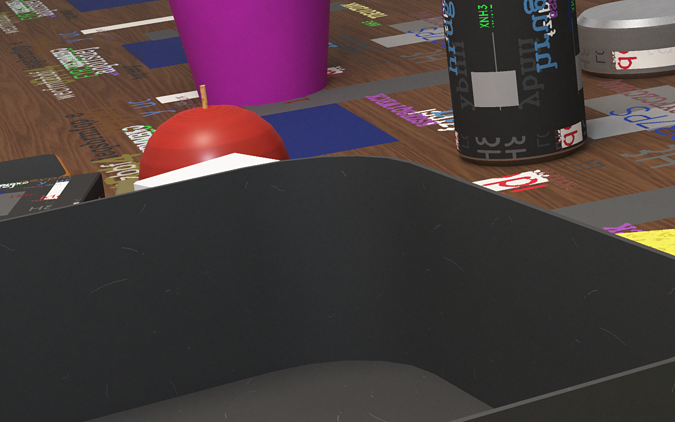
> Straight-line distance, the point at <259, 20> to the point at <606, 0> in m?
roughly 0.352 metres
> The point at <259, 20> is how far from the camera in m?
roughly 1.123 metres
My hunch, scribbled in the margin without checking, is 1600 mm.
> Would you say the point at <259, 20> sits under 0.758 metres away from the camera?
no
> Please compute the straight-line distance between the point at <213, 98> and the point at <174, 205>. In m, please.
roughly 0.534 metres
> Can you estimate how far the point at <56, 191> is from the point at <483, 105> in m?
roughly 0.22 metres
